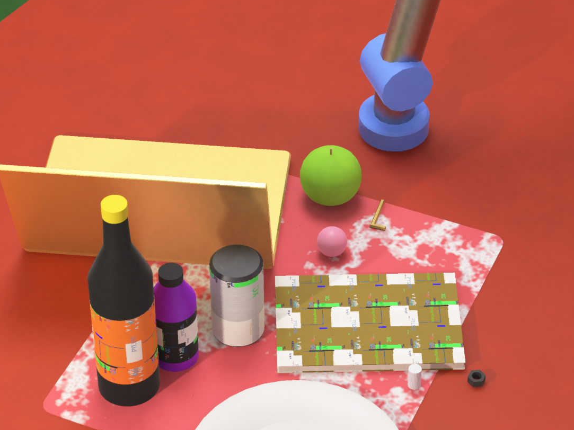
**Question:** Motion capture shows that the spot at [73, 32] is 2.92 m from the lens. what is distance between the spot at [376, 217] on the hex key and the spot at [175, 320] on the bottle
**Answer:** The distance from the spot at [376, 217] on the hex key to the spot at [175, 320] on the bottle is 0.37 m.

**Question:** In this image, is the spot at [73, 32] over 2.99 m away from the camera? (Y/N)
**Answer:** N

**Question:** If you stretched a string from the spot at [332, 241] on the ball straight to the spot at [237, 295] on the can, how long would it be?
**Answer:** The vector from the spot at [332, 241] on the ball to the spot at [237, 295] on the can has a length of 0.2 m.

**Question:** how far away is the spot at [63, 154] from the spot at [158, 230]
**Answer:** The distance from the spot at [158, 230] to the spot at [63, 154] is 0.27 m.

